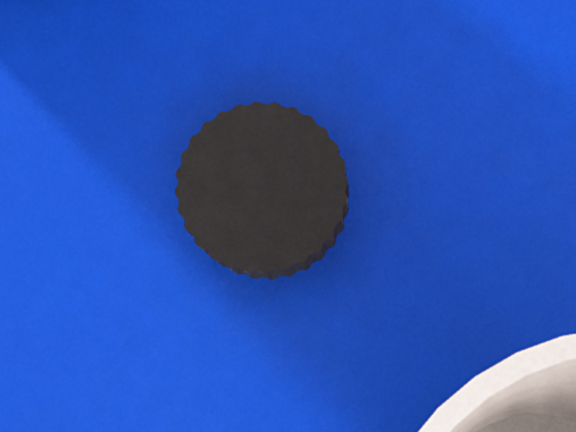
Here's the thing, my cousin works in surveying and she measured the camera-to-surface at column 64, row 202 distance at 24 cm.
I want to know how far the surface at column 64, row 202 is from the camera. 24 cm
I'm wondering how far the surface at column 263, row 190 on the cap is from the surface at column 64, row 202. 4.4 cm
